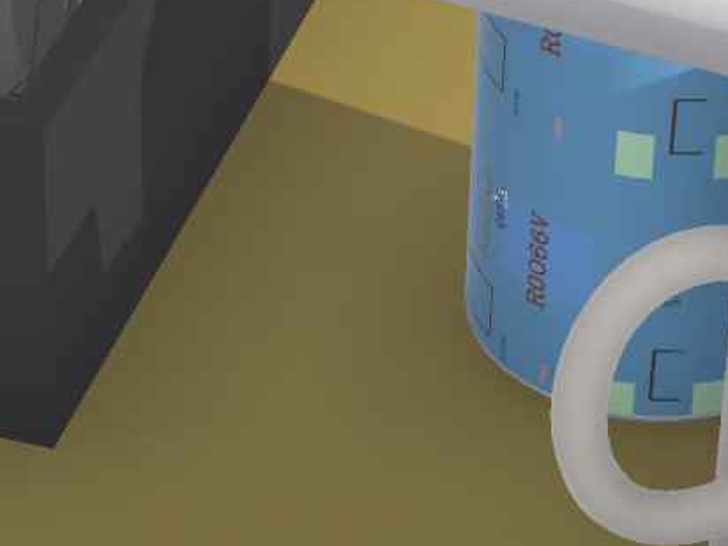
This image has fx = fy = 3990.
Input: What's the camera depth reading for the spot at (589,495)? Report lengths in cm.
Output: 71.2
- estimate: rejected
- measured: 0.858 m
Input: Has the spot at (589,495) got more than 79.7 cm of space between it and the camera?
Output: Yes
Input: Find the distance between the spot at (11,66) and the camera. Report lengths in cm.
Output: 97.4
